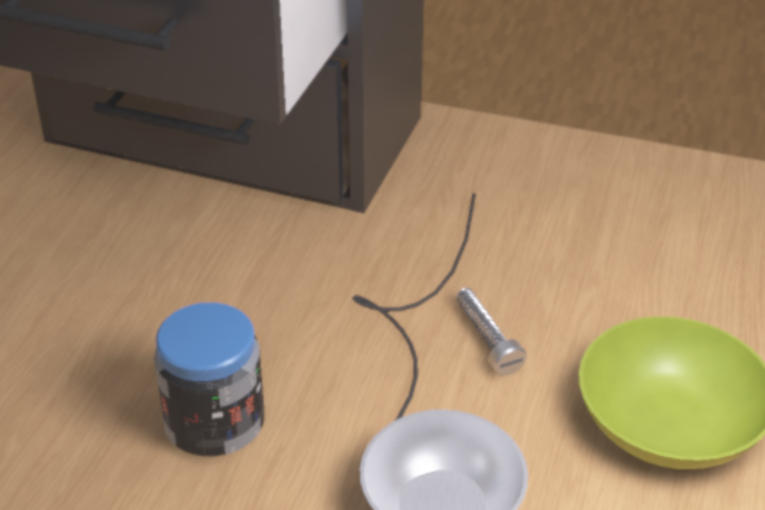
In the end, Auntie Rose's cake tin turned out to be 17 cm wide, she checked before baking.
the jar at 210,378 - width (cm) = 7.6
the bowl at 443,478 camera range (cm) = 98.4
